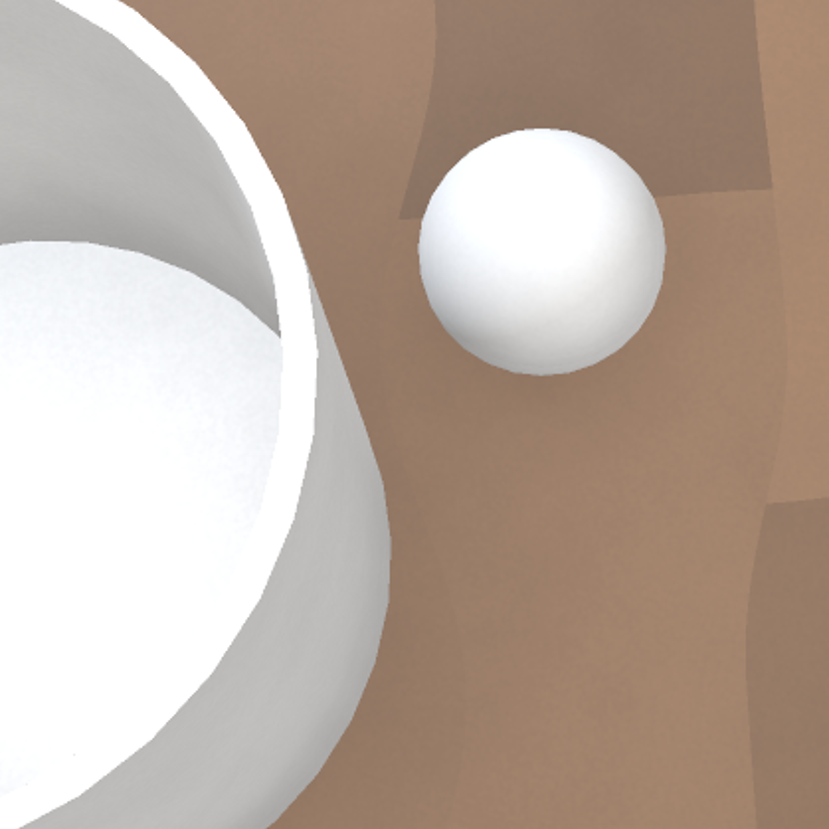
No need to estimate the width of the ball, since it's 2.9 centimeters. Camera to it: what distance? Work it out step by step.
Physical span = 2.9 cm (given)
Edge pixels: (455, 165), (629, 339)
Span in pixels = √((629 − 455)² + (339 − 165)²) = 246 px
Focal length ≈ 2710 px
Distance from the camera = focal length × physical span / span in pixels = 2710 × 2.9 / 246 = 31.9 cm
